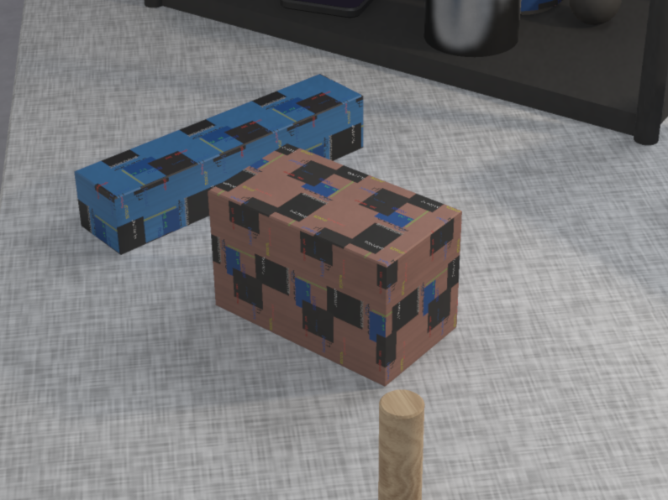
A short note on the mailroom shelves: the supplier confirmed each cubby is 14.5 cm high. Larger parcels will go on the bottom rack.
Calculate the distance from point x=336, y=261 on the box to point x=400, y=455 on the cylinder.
12.9 cm

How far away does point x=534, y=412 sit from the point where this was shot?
74.4 cm

